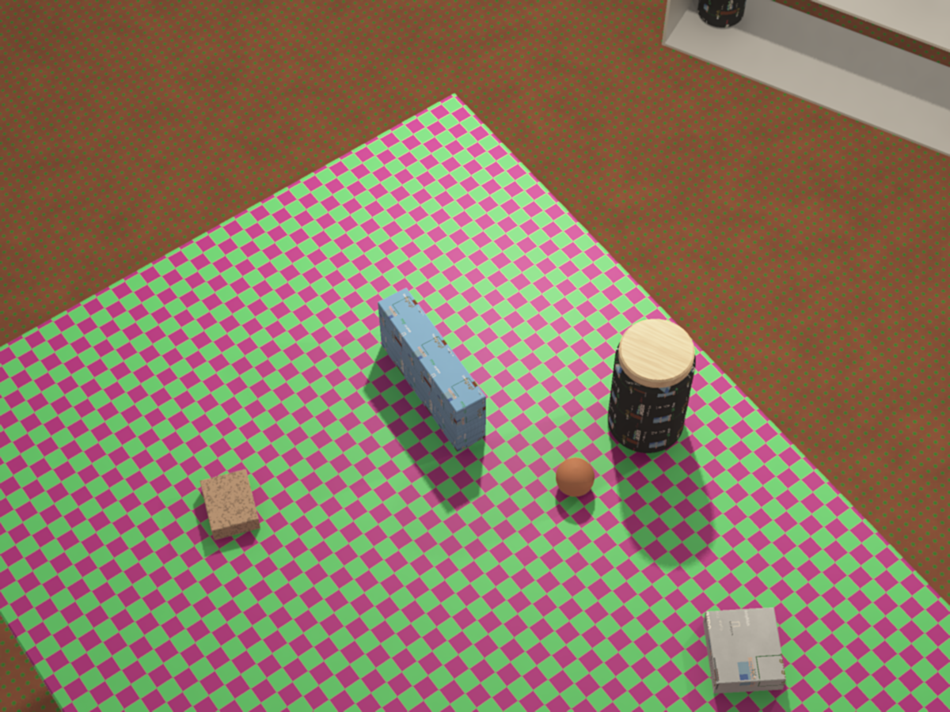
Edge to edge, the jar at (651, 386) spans 0.08 metres.
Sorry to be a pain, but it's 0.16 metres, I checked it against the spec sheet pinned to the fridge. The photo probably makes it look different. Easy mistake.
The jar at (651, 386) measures 0.16 metres across.
